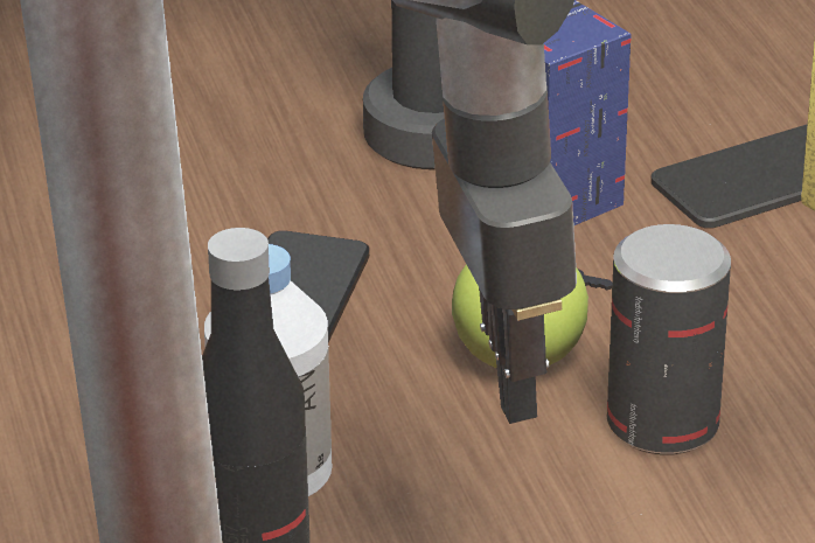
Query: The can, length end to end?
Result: 0.13 meters
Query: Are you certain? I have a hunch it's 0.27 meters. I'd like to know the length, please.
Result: 0.13 meters
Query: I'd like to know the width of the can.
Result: 0.06 meters
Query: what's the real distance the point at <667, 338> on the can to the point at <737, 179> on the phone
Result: 0.31 meters
